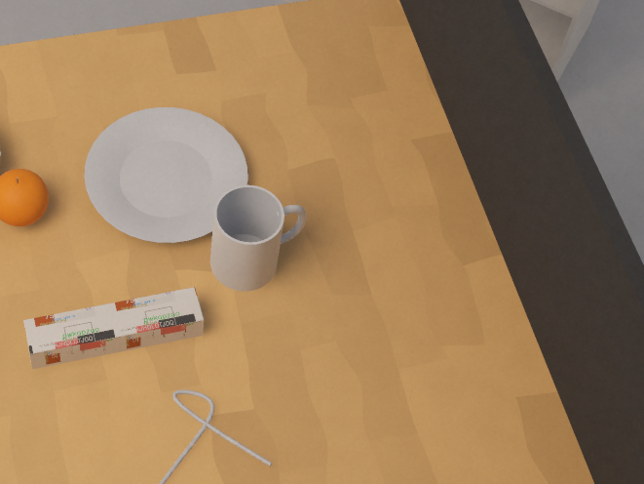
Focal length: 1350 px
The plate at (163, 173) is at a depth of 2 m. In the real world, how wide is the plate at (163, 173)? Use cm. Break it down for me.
Distance ≈ 200.0 cm, as given
Endpoints: (106, 129), (214, 211)
Apparent size = sqrt((214 - 106)^2 + (211 - 129)^2) = 136 px
Real size = distance * apparent size / focal length = 200.0 * 136 / 1350 = 20.1 cm
